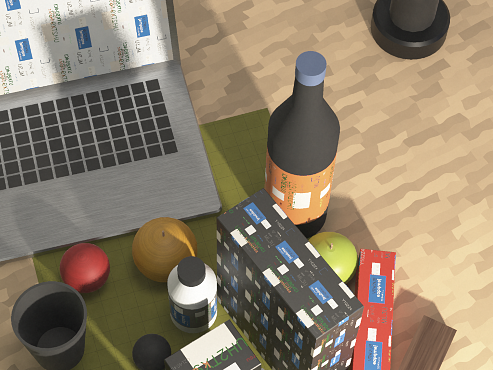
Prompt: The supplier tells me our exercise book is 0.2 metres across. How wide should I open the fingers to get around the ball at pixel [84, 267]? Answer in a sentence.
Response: I'd put it at 0.05 metres.

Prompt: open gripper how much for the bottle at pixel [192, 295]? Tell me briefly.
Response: Around 0.05 metres across.

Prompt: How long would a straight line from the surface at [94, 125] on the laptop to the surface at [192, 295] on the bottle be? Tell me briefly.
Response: Around 0.3 metres, point to point.

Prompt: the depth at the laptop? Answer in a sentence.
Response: It's roughly 1.44 metres from the lens.

